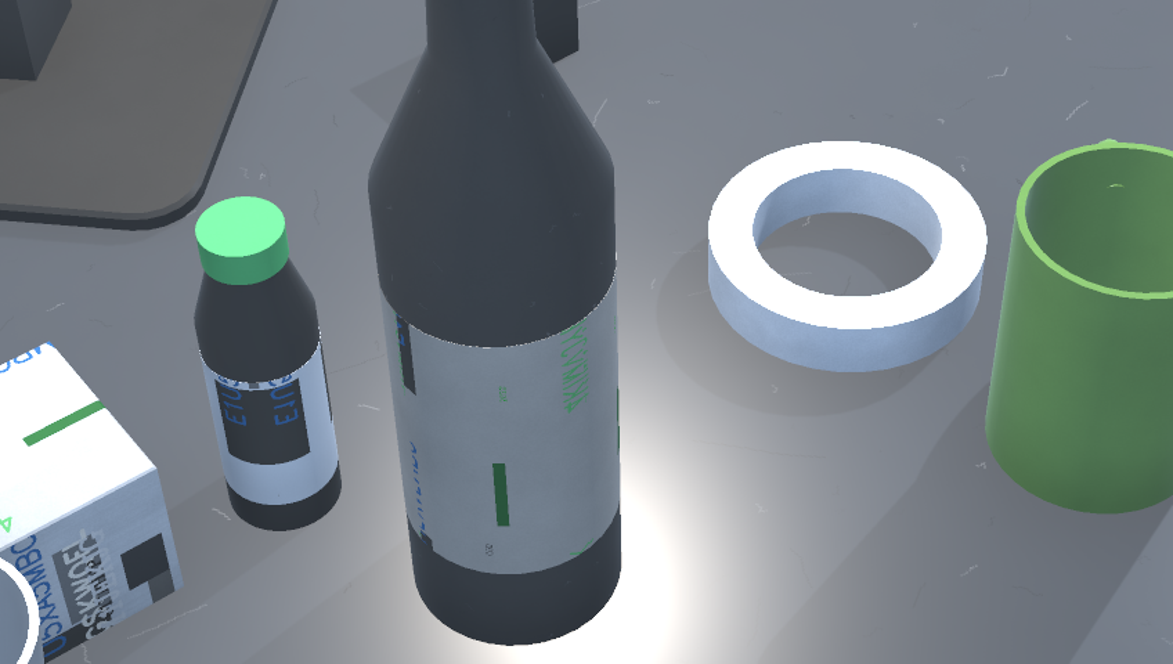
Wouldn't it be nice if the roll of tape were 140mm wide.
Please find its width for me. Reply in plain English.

Looks like 109mm.

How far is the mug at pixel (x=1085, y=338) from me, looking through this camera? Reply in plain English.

I'd say 799mm.

